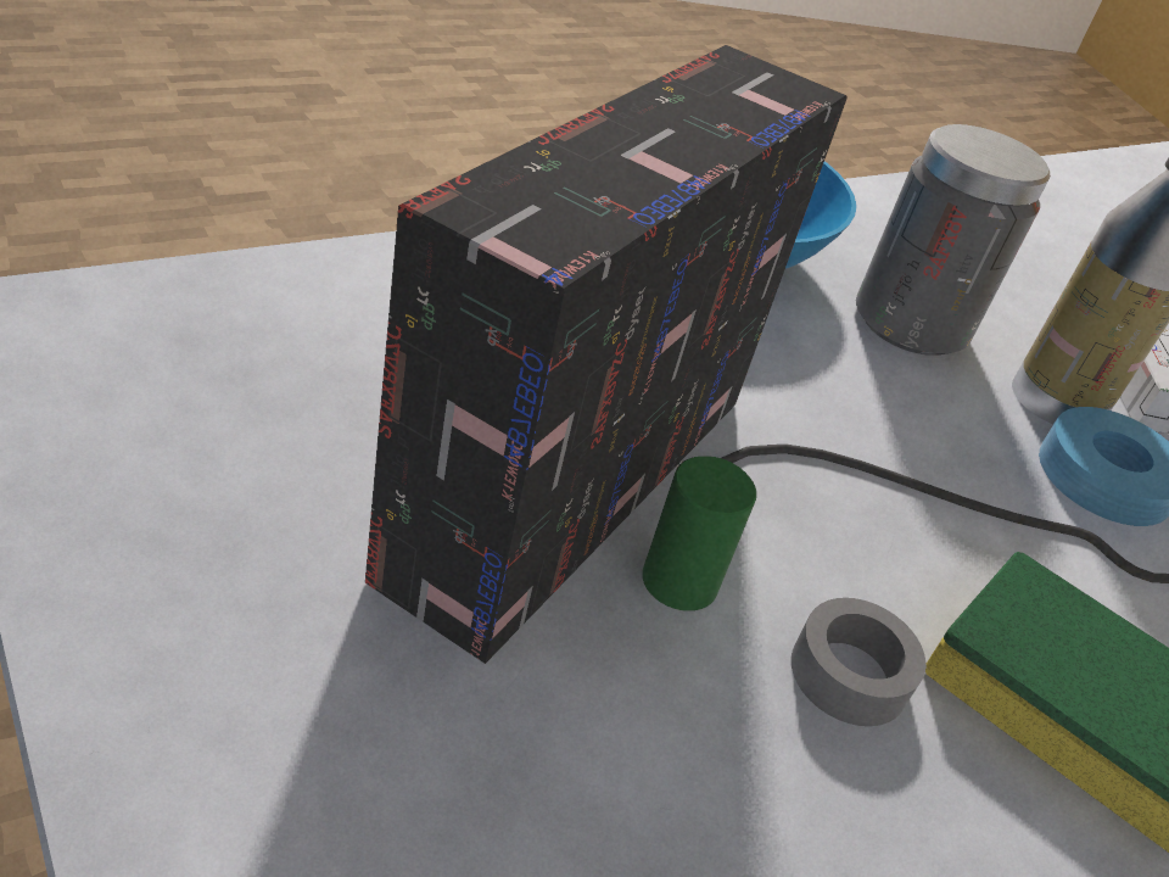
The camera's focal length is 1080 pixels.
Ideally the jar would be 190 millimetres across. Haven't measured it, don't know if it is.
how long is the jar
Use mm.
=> Approximately 128 millimetres.
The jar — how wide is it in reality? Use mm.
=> Approximately 70 millimetres.
